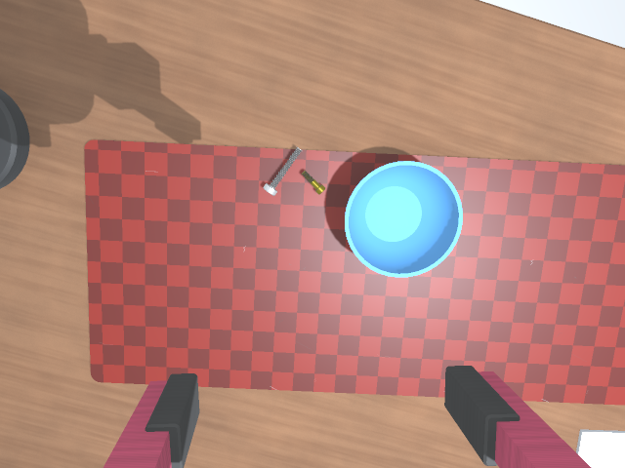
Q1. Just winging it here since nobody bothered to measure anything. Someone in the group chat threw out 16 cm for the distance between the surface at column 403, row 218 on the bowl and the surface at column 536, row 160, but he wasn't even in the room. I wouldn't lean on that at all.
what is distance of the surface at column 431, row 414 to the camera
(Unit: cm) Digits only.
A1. 44

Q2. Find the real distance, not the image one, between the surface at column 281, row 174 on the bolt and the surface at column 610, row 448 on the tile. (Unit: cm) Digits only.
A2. 39

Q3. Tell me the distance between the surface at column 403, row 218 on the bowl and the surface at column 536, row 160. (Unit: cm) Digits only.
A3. 12

